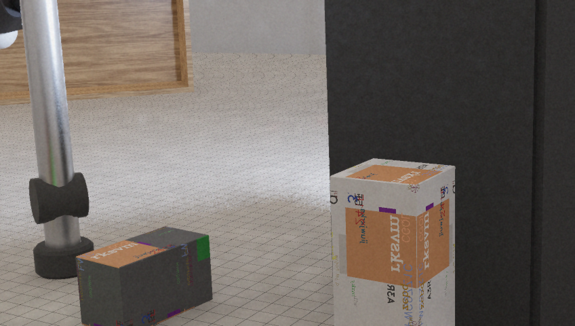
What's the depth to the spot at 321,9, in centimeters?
370 cm.
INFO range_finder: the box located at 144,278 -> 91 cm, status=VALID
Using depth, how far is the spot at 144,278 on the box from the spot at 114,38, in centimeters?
200 cm.
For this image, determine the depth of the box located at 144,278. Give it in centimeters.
91 cm.
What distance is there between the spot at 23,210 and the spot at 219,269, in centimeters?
46 cm.
